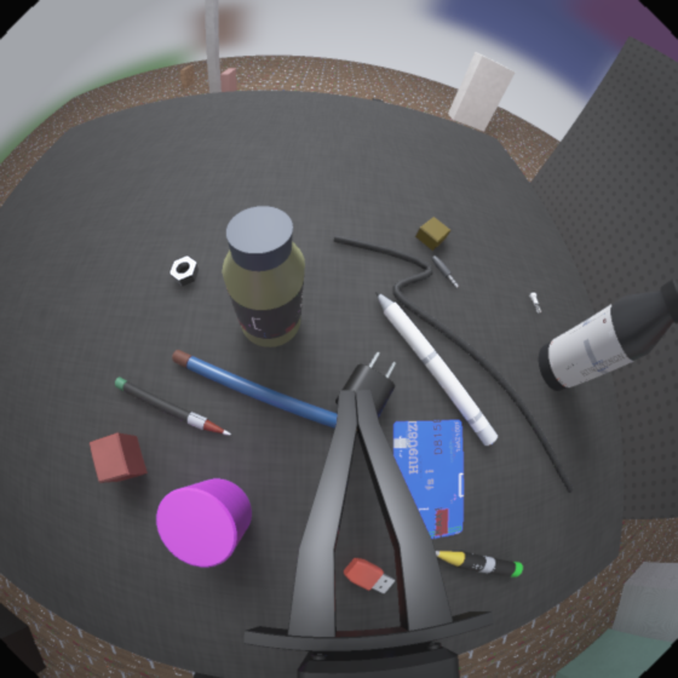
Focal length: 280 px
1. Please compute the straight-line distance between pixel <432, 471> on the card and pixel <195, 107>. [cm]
61
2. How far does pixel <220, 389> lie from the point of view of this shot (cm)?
17
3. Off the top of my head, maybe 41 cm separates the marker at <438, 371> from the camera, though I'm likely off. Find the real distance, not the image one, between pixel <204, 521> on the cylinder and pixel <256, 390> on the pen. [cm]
9
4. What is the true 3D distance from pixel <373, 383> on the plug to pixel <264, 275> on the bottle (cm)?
9
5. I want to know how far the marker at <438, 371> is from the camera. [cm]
19
